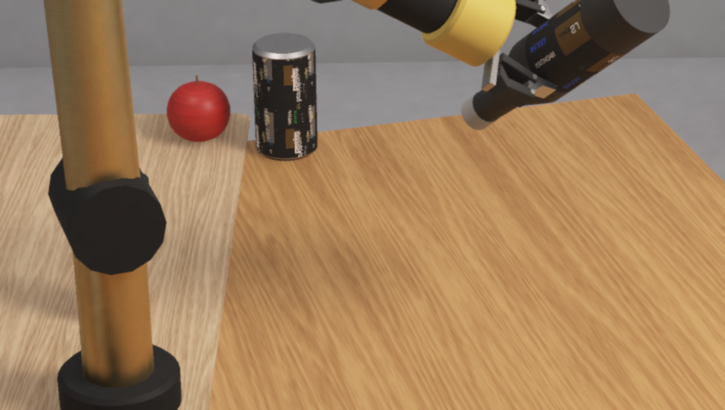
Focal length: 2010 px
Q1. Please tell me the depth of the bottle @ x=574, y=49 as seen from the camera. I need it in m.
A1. 1.63 metres.

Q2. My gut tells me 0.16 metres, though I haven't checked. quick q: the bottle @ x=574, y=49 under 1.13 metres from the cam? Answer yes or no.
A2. No.

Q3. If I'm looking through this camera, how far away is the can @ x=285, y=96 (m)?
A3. 2.08 metres.

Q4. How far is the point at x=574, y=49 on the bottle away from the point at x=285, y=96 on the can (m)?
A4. 0.52 metres.

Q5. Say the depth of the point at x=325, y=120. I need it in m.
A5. 4.25 metres.

